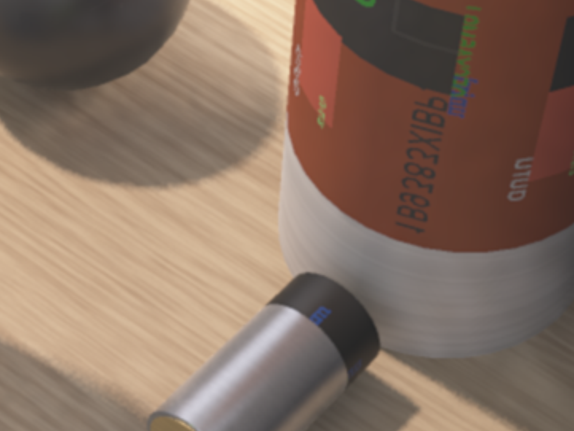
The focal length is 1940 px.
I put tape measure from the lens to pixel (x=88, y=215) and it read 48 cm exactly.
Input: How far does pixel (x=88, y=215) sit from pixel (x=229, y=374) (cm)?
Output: 7.7
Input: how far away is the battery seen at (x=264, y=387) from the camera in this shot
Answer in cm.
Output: 42
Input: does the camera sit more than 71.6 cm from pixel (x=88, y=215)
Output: no
